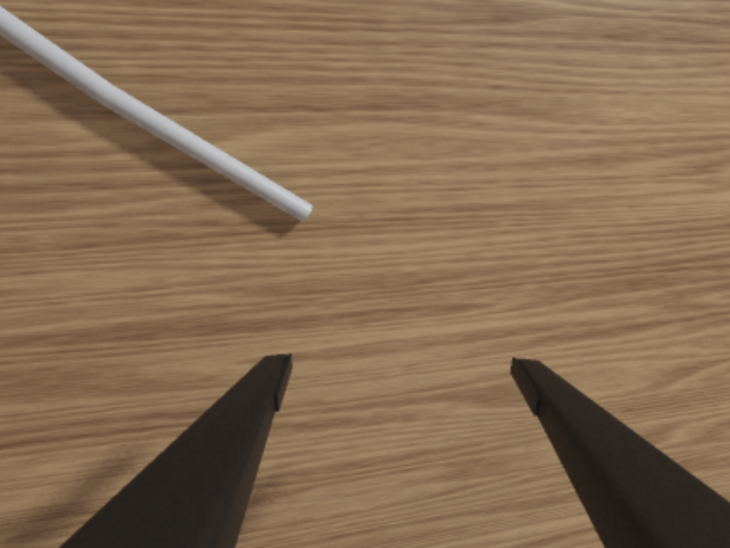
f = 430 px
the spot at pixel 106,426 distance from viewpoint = 150 millimetres
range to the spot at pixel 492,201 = 155 millimetres
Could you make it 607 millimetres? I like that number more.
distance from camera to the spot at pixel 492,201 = 155 millimetres
